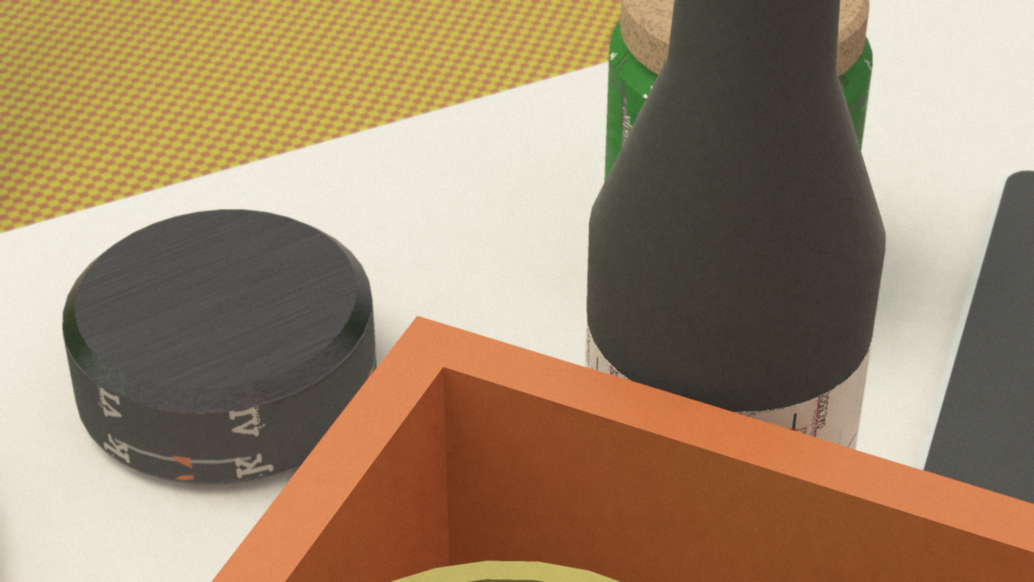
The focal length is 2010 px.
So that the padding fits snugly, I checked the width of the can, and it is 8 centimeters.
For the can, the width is 8 centimeters.
